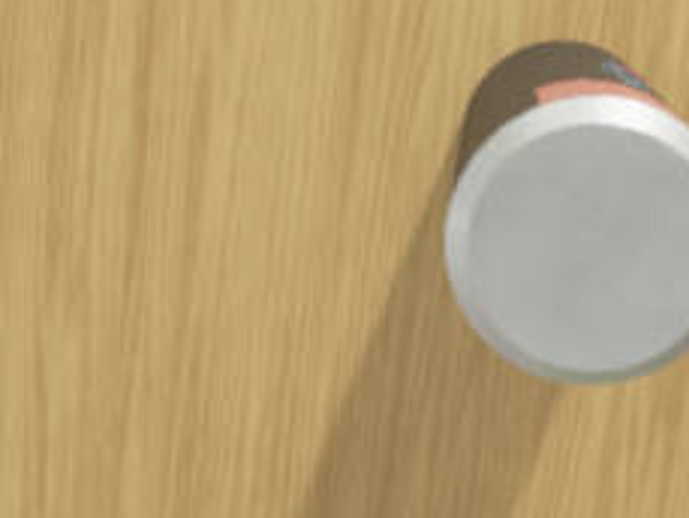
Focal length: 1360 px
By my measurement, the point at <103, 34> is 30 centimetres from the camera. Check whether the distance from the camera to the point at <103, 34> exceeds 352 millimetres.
No
